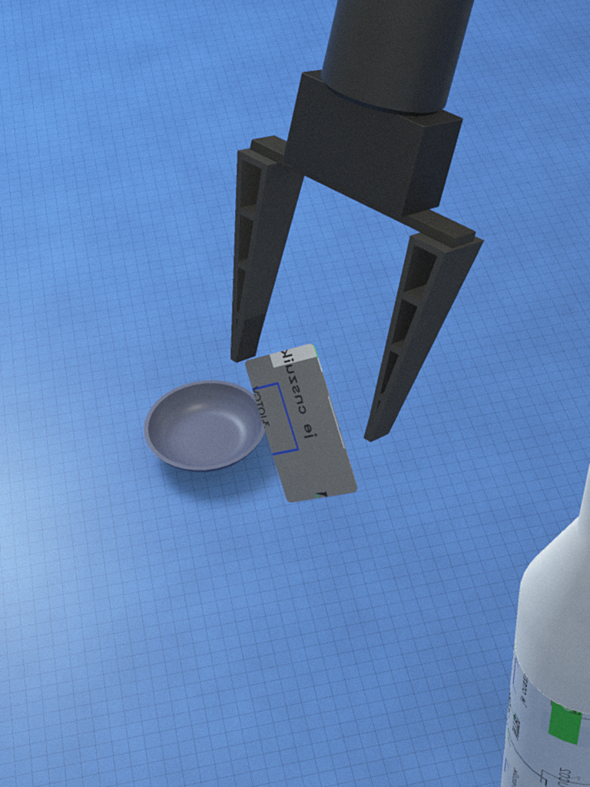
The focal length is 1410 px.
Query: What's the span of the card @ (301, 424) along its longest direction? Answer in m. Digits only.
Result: 0.085
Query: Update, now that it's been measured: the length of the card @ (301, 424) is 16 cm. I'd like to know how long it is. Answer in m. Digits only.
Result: 0.16
